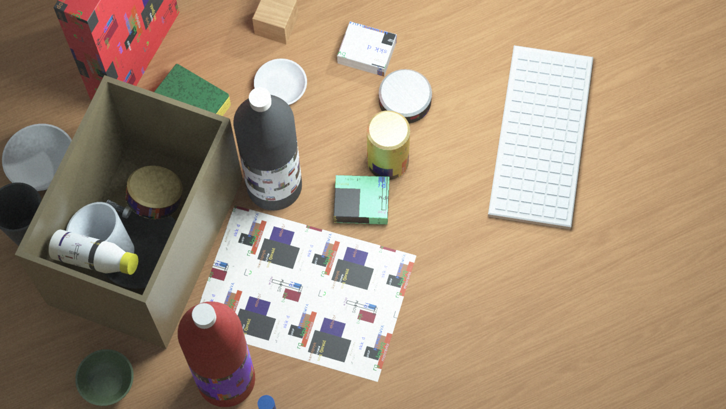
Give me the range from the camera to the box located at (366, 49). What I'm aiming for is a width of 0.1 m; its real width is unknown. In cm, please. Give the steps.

Actual size ≈ 8.3 cm
Edges: (342, 41), (391, 55)
Apparent size = √((391 − 342)² + (55 − 41)²) = 51 px
Focal length ≈ 1500 px
Distance from the camera = focal length × actual size / apparent size = 1500 × 8.3 / 51 = 244.1 cm
